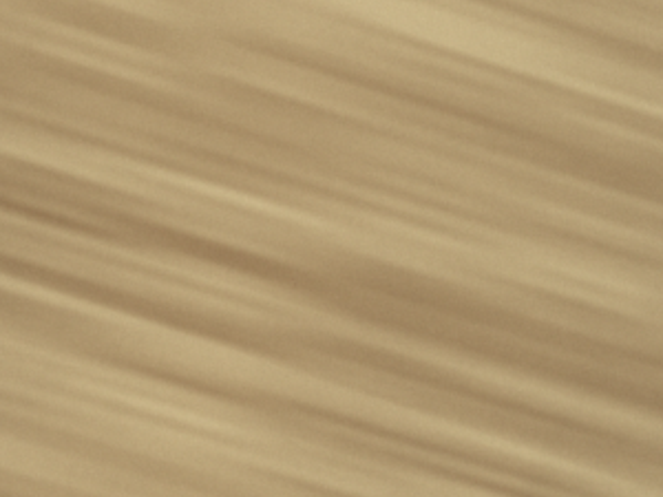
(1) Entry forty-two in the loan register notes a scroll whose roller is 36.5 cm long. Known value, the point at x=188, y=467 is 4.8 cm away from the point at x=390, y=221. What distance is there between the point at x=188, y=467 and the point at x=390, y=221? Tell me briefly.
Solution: The 3D distance between the point at x=188, y=467 and the point at x=390, y=221 comes to 4.8 cm.
